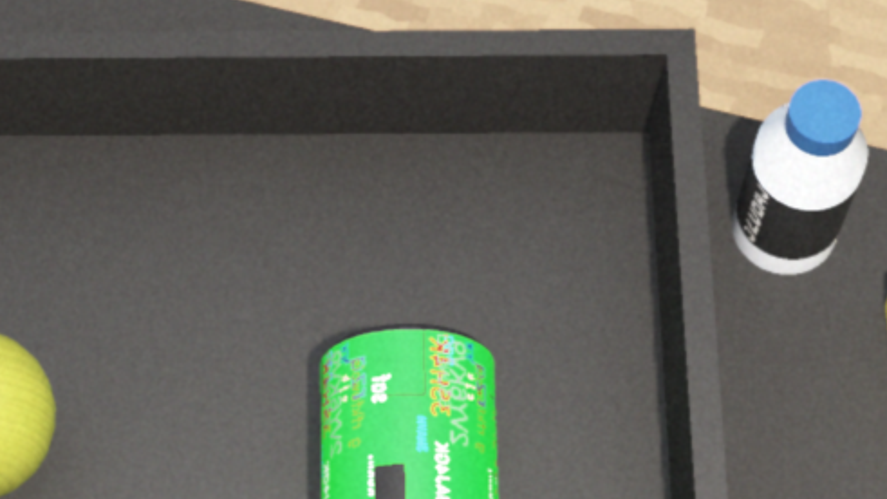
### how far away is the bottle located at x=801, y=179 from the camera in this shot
approx. 111.7 cm

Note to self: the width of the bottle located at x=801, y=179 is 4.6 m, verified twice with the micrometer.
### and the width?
That 4.6 m doesn't fit this picture. I'd estimate 4.6 cm.

